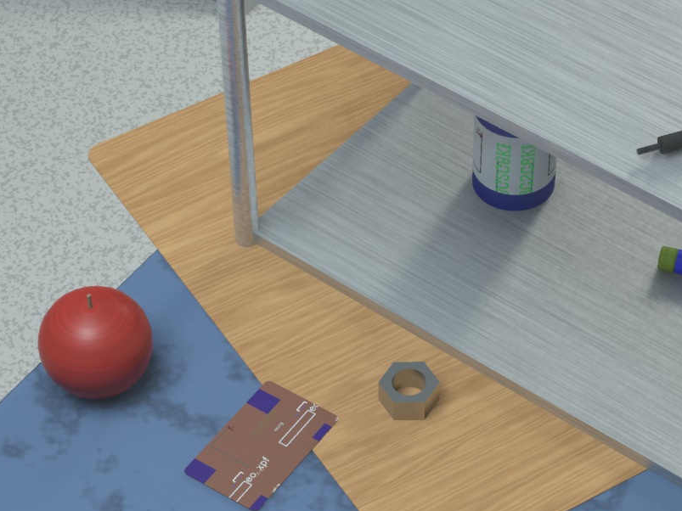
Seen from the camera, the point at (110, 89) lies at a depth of 2.7 m.
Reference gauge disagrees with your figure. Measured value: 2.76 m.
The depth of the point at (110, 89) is 2.76 m.
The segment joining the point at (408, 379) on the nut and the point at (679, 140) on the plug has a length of 0.27 m.
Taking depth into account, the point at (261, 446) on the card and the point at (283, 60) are 1.42 m apart.
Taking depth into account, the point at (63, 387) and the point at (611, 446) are 0.34 m apart.
